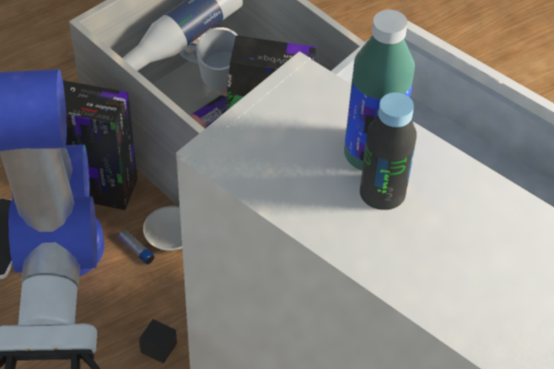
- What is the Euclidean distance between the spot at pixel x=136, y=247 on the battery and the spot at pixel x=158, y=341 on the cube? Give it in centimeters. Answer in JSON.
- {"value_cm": 18.6}
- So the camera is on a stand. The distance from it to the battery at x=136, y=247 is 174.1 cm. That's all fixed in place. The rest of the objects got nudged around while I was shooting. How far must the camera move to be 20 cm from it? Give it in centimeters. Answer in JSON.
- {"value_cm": 154.1}
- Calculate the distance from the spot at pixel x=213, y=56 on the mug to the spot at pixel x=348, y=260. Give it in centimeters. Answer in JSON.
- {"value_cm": 89.9}
